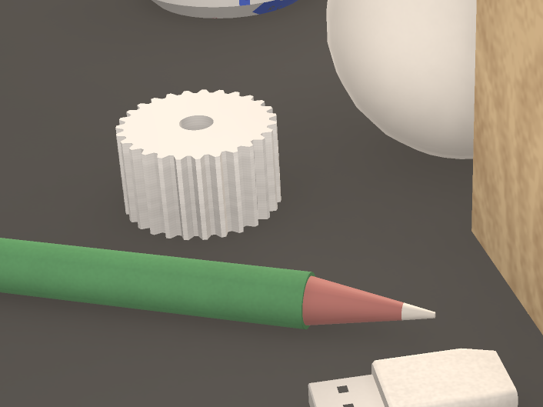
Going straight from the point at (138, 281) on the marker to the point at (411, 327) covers 5 centimeters.
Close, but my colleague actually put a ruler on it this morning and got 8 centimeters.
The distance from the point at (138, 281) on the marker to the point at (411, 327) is 8 centimeters.
